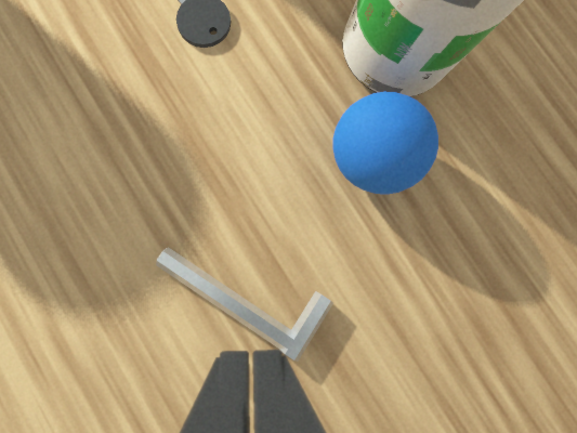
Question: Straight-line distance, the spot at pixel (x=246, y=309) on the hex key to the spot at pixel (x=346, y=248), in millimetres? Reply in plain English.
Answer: I get 53 millimeters.

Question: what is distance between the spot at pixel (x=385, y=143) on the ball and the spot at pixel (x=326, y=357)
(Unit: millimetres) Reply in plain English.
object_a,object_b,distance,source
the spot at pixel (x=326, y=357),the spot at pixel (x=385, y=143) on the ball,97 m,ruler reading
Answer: That 97 m doesn't fit this picture. I'd estimate 97 millimeters.

